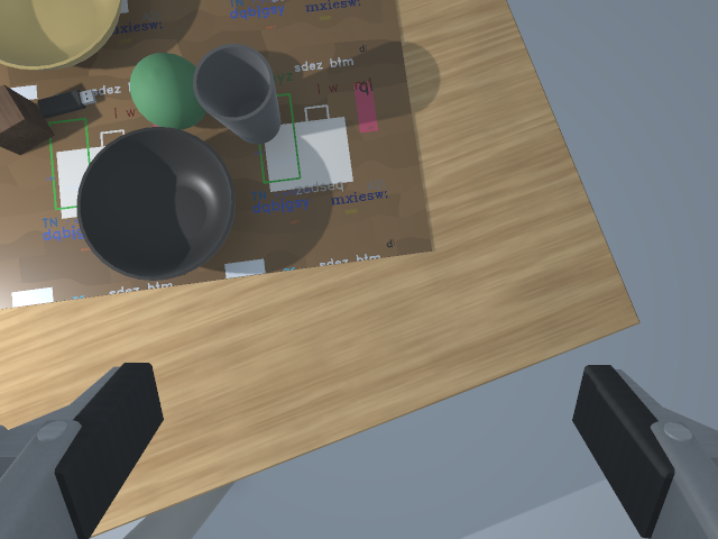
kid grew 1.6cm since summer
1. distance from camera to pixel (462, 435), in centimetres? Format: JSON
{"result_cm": 113}
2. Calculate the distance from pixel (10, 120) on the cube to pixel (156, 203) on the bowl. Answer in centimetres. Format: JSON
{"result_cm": 13.9}
